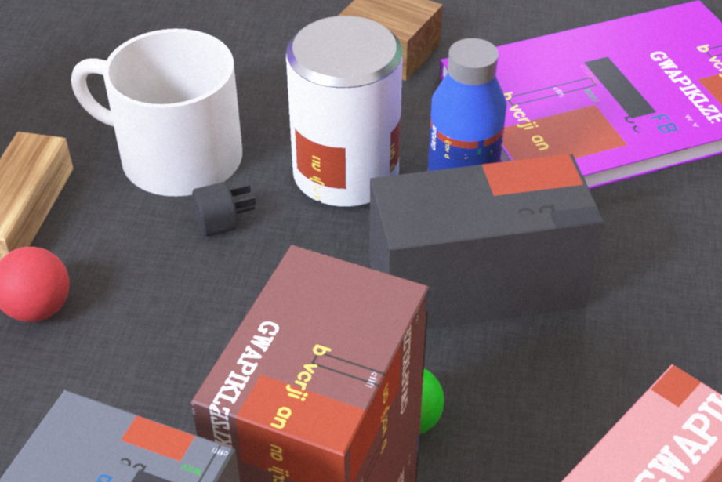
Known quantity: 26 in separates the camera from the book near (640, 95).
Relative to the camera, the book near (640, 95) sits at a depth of 26 in.
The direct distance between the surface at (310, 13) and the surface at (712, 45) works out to 10.1 in.
